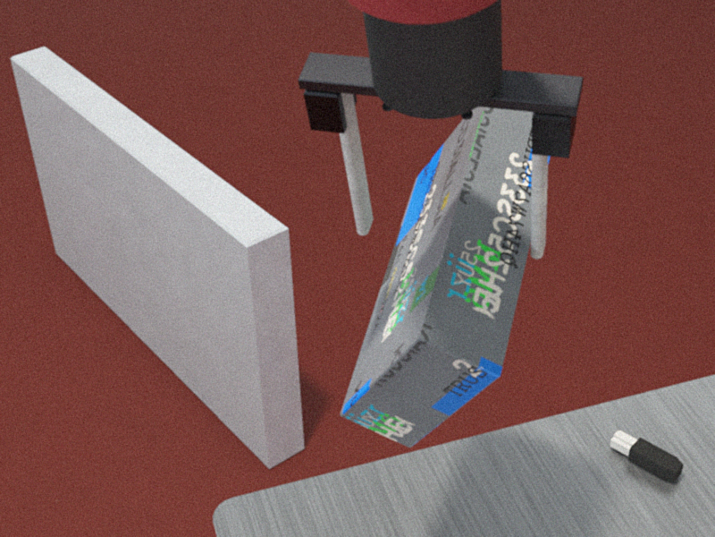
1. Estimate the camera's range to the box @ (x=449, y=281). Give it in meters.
0.488
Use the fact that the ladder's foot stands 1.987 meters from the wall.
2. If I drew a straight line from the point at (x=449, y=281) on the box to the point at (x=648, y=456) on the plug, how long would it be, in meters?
0.31
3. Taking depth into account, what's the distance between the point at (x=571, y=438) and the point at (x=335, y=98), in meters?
0.385
